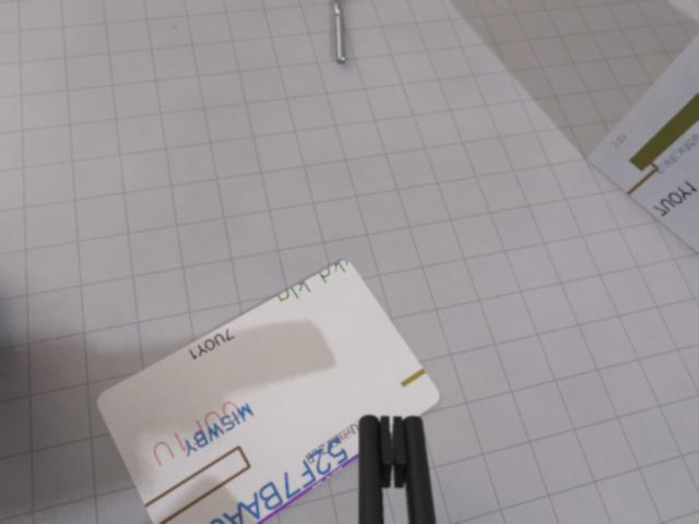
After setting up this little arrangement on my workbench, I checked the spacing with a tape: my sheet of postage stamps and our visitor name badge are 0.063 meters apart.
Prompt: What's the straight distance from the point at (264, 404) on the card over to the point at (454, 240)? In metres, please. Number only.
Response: 0.084

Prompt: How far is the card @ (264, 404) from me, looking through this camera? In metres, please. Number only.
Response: 0.157

